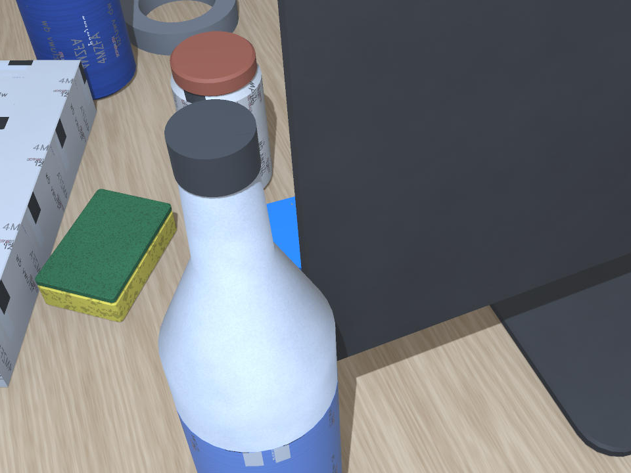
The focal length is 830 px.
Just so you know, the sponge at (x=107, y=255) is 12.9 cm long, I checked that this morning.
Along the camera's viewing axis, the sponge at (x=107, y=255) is 78 cm out.
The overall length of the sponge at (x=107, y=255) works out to 12.9 cm.
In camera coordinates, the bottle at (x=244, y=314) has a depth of 41.4 cm.
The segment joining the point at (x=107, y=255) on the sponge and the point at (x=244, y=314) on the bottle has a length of 40.8 cm.
